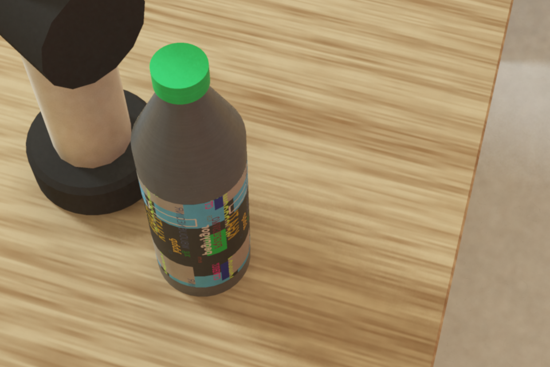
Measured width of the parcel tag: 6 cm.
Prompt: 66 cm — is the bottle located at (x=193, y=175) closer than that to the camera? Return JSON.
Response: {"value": true}

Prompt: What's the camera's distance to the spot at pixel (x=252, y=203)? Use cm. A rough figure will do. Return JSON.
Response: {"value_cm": 64}

